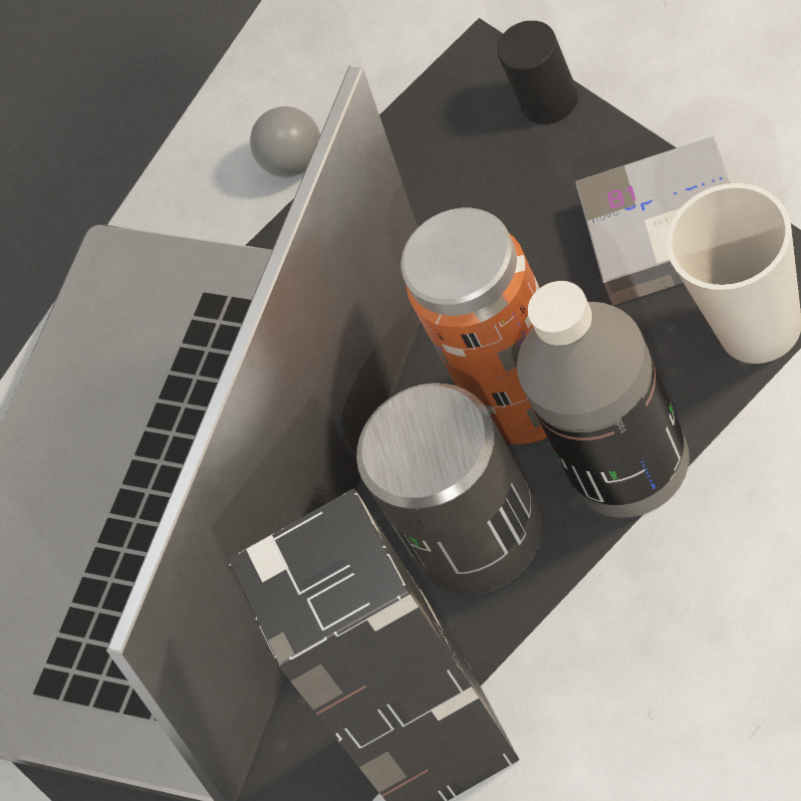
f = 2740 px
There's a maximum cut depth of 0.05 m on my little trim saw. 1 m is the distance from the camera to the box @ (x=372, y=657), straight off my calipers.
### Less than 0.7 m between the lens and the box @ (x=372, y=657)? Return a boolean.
false

